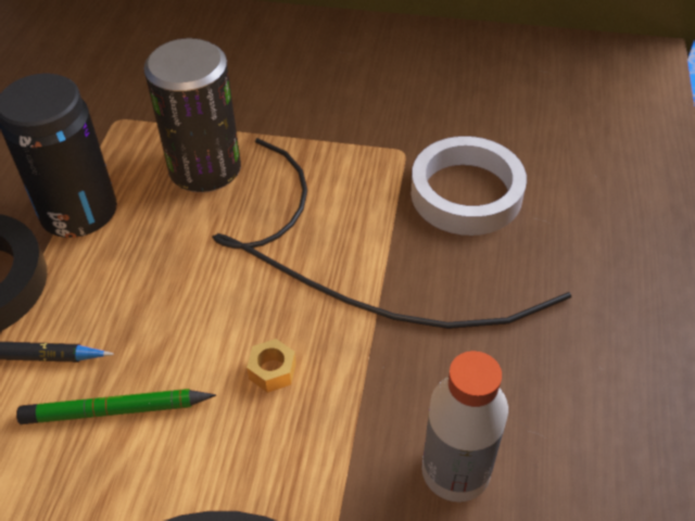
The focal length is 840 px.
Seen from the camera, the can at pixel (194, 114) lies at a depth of 26.7in.
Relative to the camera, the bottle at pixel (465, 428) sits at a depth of 19.6in.
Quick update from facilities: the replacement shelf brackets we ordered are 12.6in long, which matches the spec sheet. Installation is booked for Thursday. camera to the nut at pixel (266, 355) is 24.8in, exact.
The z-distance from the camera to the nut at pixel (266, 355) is 24.8in.
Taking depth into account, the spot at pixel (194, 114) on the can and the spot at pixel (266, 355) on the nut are 8.1in apart.
